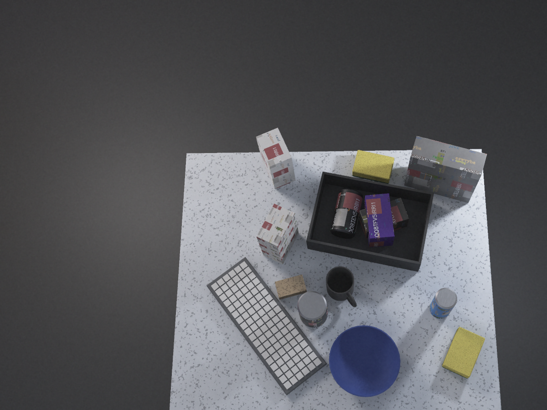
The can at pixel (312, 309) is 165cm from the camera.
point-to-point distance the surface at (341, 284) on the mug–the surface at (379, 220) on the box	18cm
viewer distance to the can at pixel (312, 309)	165cm
